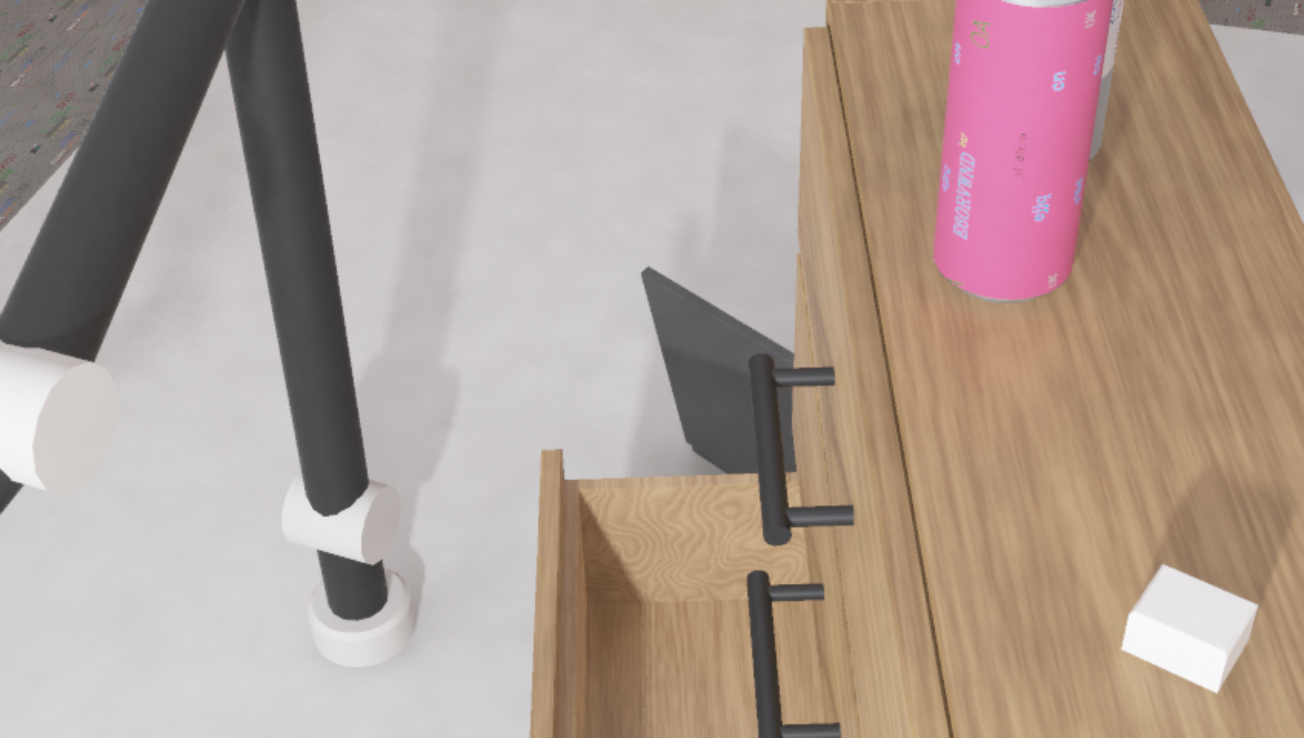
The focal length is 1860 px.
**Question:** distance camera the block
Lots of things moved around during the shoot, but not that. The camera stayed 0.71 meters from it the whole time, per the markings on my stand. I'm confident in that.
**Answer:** 0.71 meters

